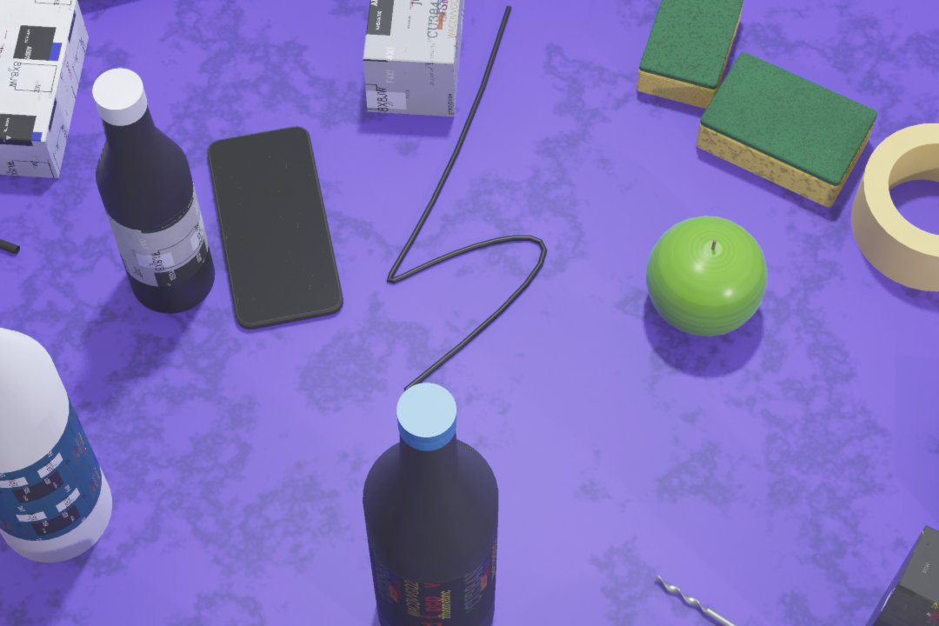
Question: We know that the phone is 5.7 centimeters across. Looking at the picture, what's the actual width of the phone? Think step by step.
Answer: Actual size ≈ 5.7 cm (from the question)
Answer: 5.7 cm
